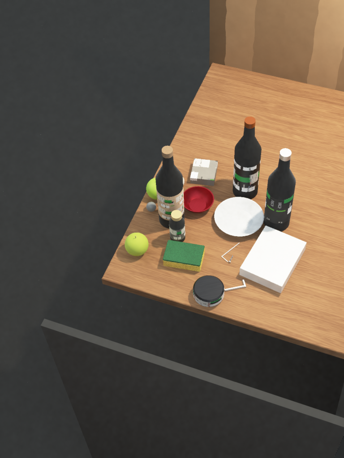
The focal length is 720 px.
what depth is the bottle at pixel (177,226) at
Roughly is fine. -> 201 cm
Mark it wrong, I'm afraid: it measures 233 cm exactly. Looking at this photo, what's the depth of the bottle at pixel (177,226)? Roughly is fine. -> 233 cm
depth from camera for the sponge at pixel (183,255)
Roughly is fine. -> 233 cm
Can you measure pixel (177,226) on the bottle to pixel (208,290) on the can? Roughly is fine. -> 24 cm
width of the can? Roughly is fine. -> 10 cm
